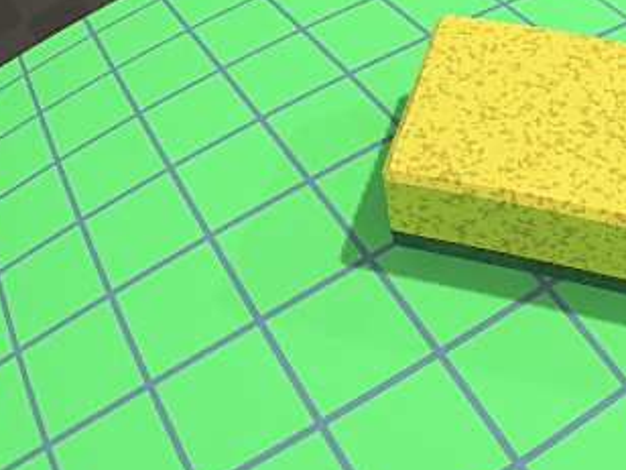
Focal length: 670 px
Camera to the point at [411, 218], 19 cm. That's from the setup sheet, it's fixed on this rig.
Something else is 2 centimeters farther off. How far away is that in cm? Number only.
21
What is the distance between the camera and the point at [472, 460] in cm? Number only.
16.3
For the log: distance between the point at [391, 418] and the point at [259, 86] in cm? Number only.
14.6
